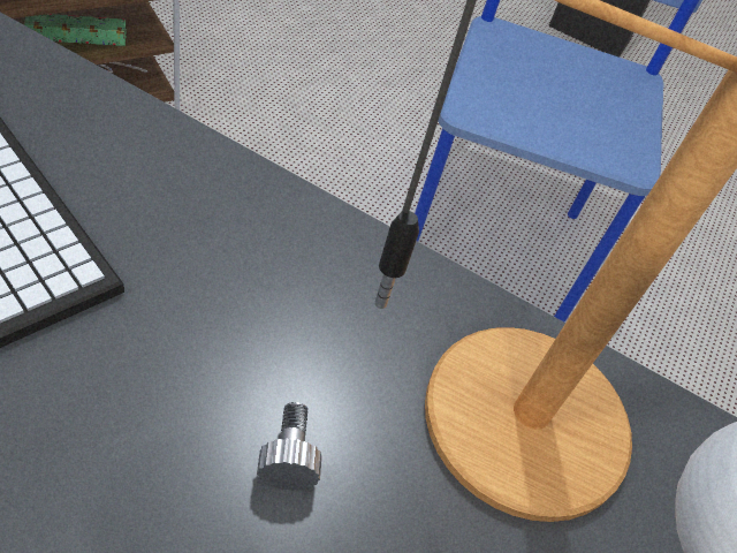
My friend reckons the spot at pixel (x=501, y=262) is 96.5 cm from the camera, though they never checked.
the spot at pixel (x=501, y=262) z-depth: 189.6 cm
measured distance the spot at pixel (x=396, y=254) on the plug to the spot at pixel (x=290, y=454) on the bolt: 16.8 cm
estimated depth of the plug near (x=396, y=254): 35.3 cm
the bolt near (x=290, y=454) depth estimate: 45.9 cm
